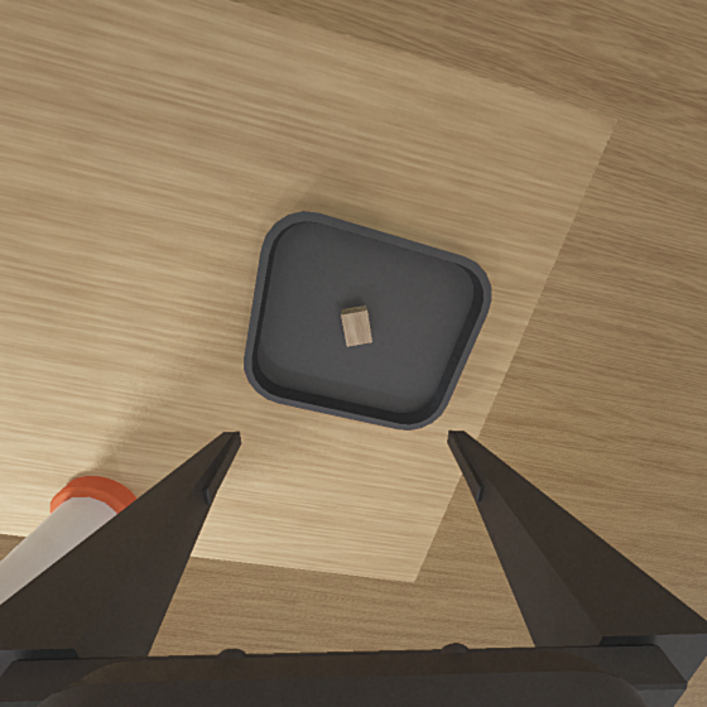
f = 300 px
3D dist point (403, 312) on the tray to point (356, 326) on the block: 0.051 m
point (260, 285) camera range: 0.259 m
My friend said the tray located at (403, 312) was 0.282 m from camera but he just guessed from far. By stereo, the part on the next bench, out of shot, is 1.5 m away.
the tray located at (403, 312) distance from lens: 0.293 m
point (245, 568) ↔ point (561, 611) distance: 1.726 m
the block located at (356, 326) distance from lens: 0.275 m
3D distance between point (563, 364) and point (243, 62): 1.207 m
